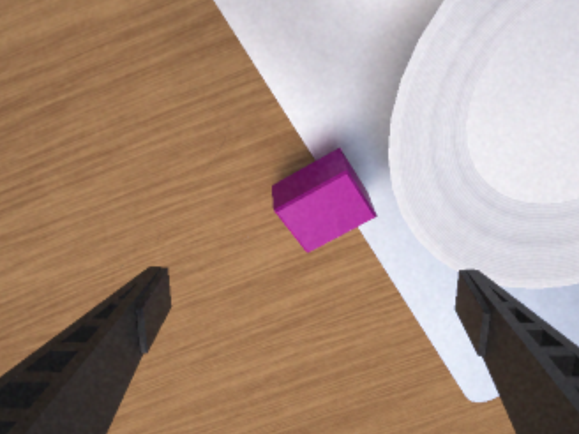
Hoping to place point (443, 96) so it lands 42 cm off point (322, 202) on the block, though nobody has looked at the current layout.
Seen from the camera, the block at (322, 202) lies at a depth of 20.5 cm.
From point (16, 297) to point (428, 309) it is 21.7 cm.
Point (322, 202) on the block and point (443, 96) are 6.6 cm apart.
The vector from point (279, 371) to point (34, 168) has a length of 17.8 cm.
